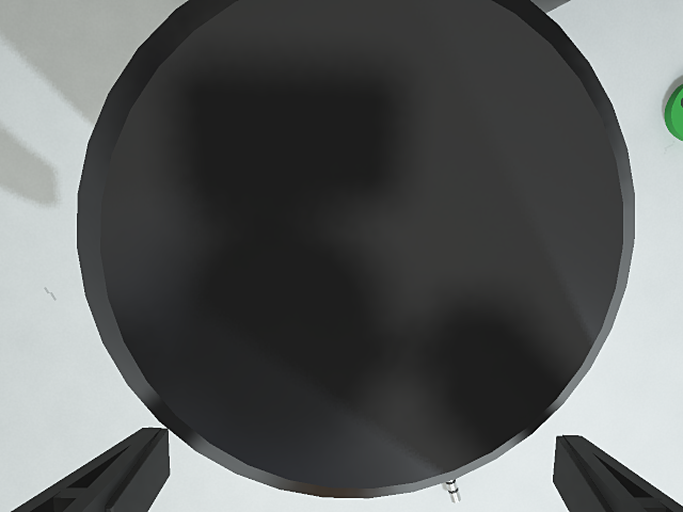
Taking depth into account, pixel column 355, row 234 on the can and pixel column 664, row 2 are 16.3 cm apart.
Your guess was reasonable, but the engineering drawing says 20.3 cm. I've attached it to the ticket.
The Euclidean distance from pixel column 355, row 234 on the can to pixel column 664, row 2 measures 20.3 cm.
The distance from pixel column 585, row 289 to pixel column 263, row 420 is 5.7 cm.
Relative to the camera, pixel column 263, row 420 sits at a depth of 9.7 cm.
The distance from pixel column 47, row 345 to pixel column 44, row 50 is 10.6 cm.
